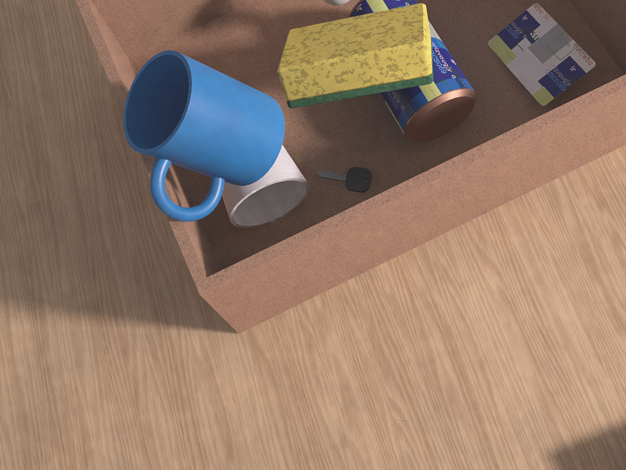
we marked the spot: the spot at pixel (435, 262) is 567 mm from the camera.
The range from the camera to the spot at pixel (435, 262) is 567 mm.
